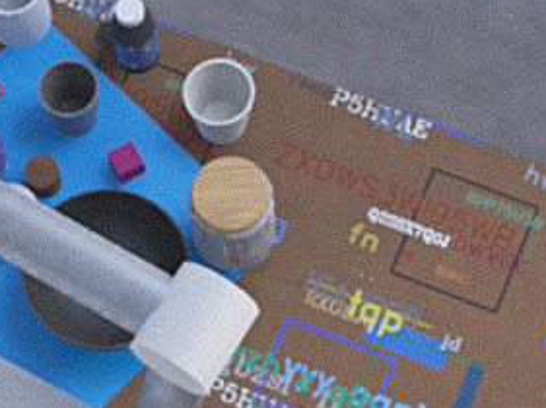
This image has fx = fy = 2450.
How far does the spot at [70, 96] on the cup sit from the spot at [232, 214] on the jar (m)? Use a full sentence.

Measured in 3D, the distance from the spot at [232, 214] on the jar to the spot at [70, 96] on the cup is 0.29 meters.

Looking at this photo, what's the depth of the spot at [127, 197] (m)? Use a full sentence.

The distance between the lens and the spot at [127, 197] is 2.65 meters.

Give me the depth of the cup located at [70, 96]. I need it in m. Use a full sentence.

Along the camera's viewing axis, the cup located at [70, 96] is 2.74 meters out.

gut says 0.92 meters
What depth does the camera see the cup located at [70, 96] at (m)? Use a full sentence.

The distance between the lens and the cup located at [70, 96] is 2.74 meters.

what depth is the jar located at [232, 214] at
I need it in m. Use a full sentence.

The distance from the camera to the jar located at [232, 214] is 2.56 meters.

